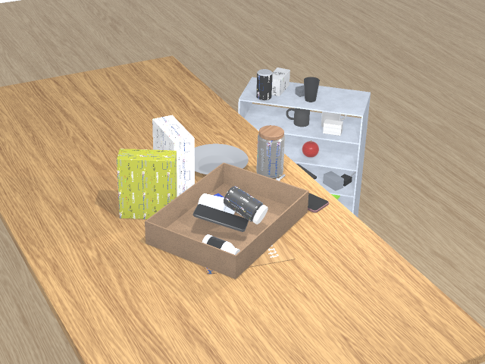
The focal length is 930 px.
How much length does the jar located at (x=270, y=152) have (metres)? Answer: 0.16 metres
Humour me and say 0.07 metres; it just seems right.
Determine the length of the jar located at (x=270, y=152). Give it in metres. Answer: 0.16 metres
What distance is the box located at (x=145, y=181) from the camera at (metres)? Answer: 2.67 metres
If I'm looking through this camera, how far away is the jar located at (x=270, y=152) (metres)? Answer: 2.9 metres
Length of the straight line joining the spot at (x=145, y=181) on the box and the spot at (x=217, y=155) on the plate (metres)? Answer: 0.45 metres
